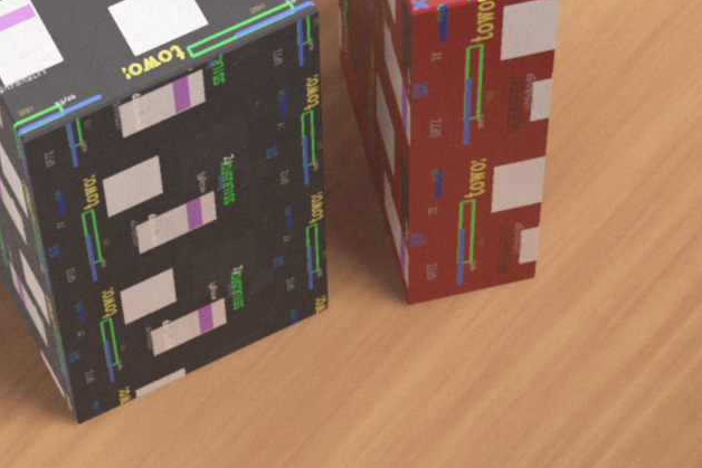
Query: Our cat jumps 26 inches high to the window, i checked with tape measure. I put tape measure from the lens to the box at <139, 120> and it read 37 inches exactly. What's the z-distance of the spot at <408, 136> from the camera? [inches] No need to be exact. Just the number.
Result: 40
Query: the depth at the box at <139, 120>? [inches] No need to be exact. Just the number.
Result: 37
